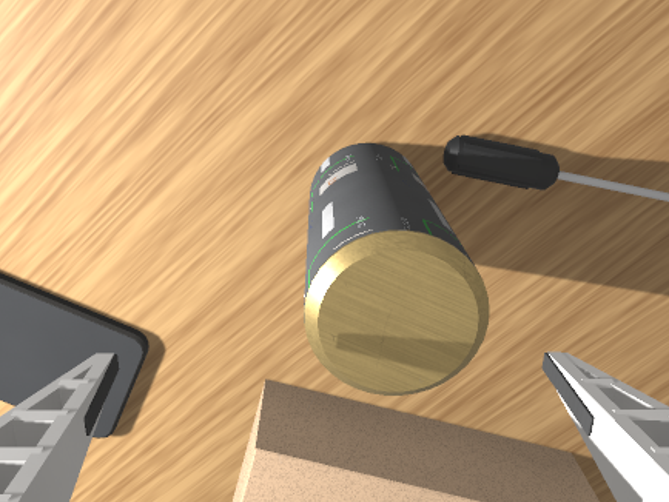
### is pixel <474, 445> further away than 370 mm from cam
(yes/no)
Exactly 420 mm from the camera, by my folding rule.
Yes.

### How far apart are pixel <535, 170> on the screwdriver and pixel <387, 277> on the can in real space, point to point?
It comes to 174 mm.

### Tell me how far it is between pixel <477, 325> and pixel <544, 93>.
I get 191 mm.

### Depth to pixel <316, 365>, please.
The depth is 419 mm.

